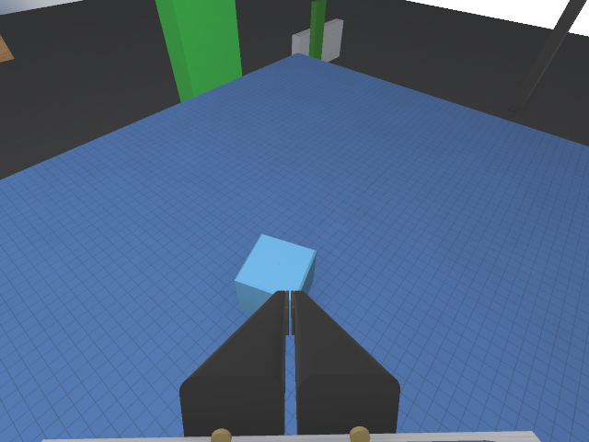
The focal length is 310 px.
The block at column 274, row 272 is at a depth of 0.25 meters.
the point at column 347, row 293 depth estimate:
0.298 meters
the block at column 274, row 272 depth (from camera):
0.25 meters
